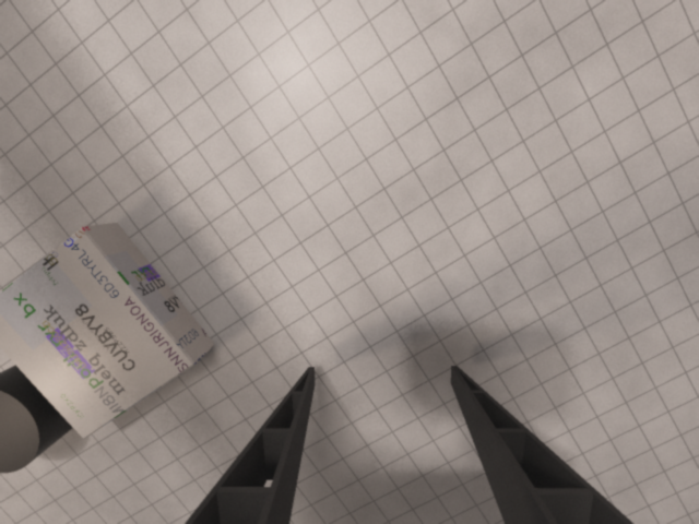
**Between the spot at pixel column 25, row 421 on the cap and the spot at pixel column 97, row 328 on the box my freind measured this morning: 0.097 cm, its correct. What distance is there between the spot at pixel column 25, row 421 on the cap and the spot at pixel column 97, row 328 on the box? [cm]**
0.097 cm can't be right. It looks like about 6.1 cm.

